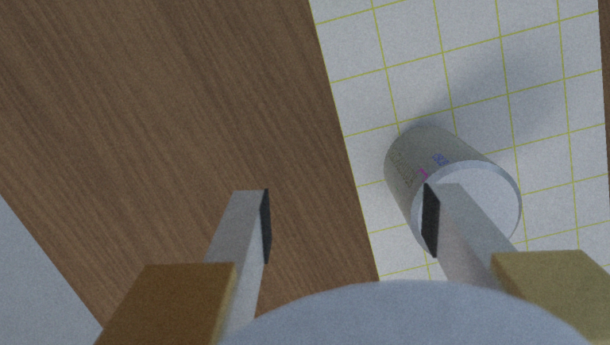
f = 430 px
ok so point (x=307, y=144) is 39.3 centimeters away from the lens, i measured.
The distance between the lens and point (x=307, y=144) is 39.3 centimeters.
